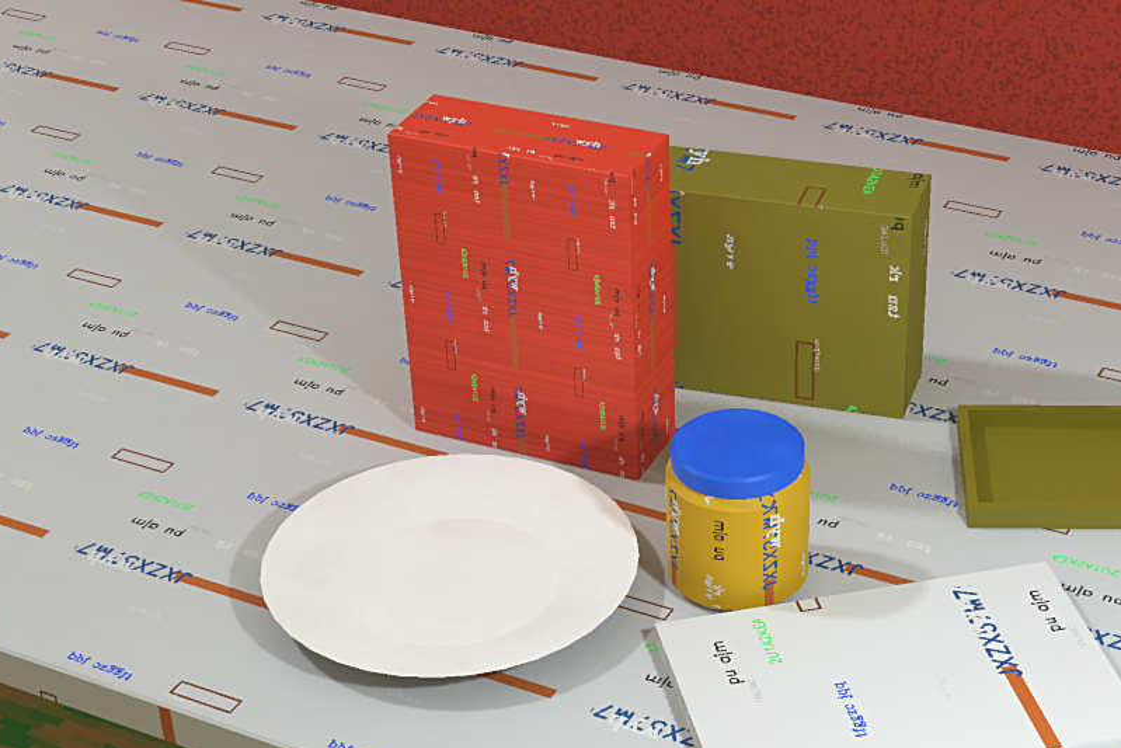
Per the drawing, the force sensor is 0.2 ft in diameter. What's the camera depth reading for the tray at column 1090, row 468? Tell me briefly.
Close to 5 ft.
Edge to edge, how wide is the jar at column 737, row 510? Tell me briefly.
I'd estimate 0.3 ft.
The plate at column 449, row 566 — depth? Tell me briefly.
Estimated at 4.8 ft.
